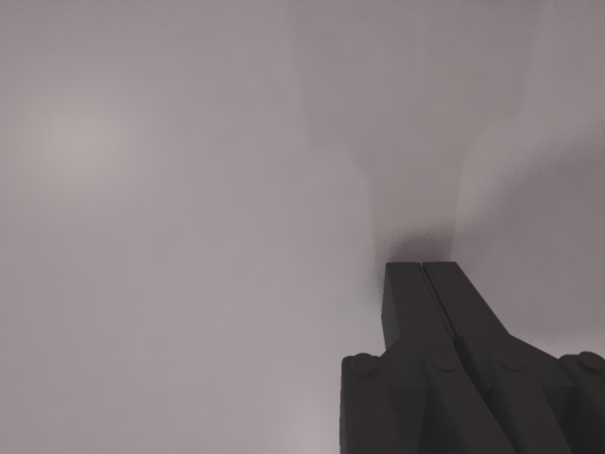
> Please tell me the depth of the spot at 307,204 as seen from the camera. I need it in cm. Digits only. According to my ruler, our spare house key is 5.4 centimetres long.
10.6
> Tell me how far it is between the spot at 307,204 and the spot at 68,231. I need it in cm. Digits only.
6.3
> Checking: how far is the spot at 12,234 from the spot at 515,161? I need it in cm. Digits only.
13.3
